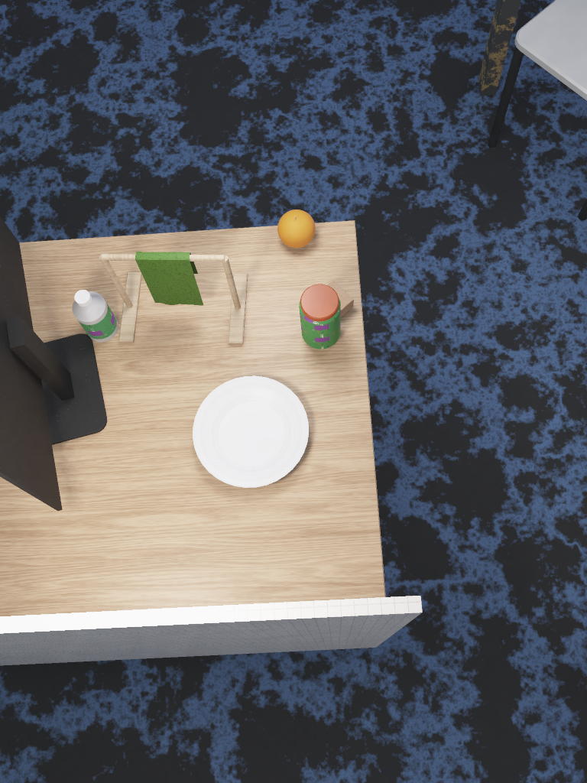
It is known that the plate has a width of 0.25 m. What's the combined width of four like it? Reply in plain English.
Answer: That comes to 1 m.
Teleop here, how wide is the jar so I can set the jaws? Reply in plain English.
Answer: 0.08 m wide.
